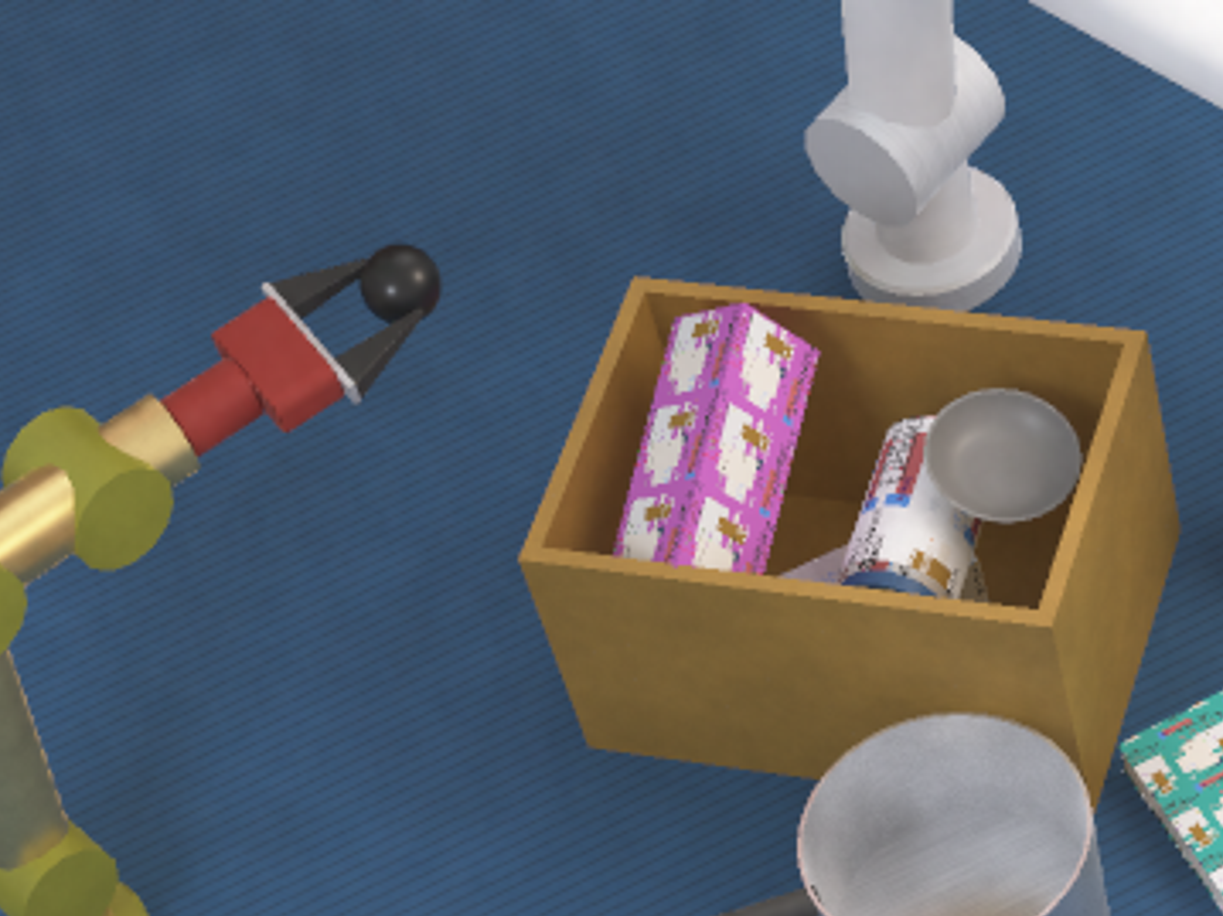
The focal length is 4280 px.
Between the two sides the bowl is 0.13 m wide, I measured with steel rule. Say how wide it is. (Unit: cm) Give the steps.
Physical size: about 13.0 cm (as stated)
Answer: 13.0 cm
